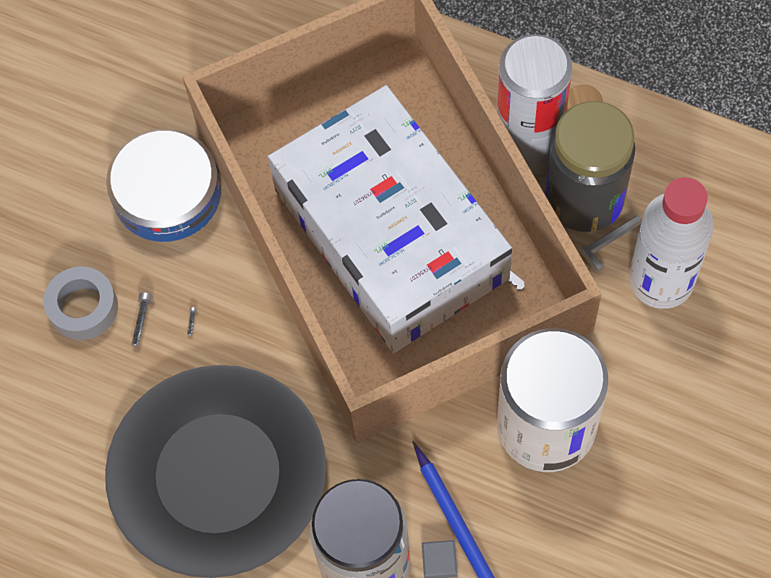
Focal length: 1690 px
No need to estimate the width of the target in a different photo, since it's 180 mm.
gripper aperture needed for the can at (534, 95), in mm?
51 mm
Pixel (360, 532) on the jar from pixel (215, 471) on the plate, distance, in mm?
184 mm
